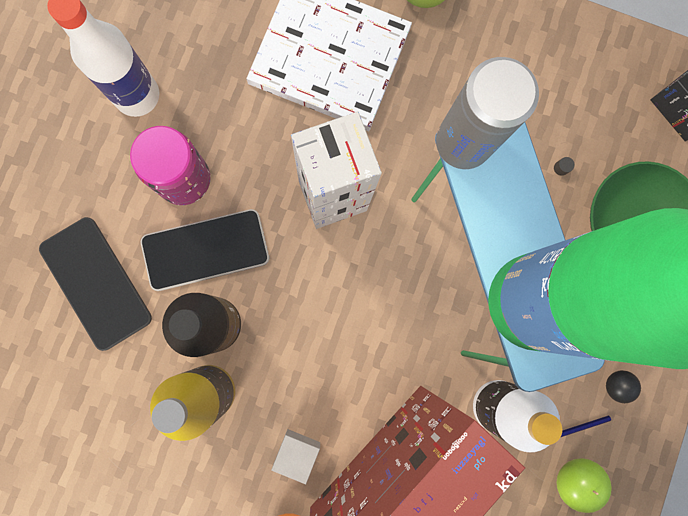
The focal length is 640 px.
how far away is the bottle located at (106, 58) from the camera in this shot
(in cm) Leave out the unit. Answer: 67
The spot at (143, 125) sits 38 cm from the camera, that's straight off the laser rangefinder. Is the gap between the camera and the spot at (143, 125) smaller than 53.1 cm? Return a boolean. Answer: true
